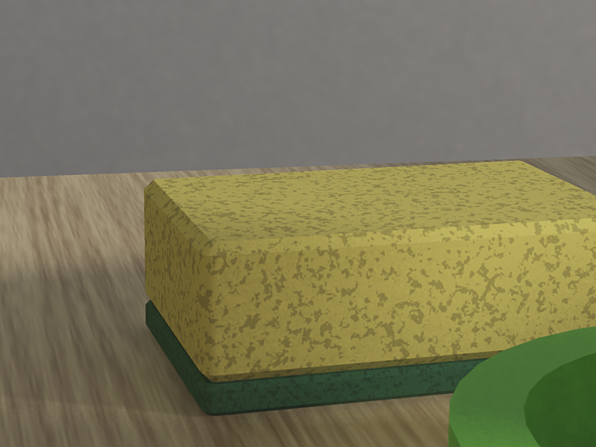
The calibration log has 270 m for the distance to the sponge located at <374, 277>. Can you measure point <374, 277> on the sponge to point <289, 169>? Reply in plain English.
Just about 206mm.
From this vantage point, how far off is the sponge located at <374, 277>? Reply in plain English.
Roughly 269mm. The 270 m figure must have the wrong number or unit.
